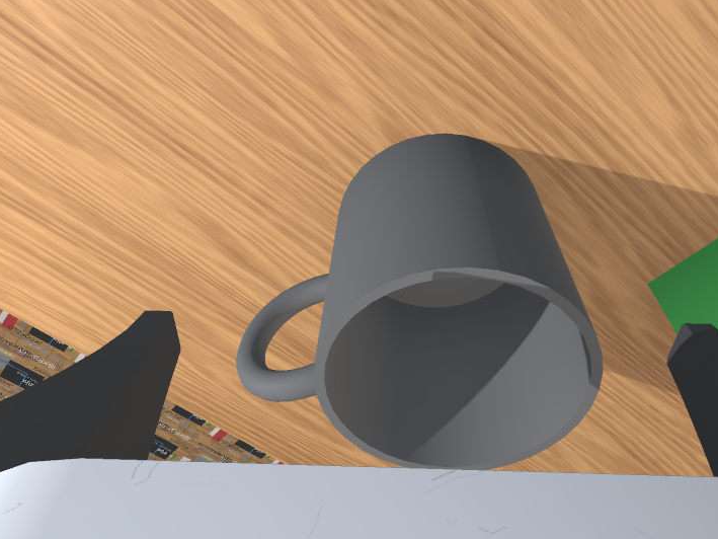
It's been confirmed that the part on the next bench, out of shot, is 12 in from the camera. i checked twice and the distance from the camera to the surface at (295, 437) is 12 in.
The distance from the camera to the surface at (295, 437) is 12 in.
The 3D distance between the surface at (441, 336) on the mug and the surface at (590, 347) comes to 3.3 in.
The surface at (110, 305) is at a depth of 10.2 in.
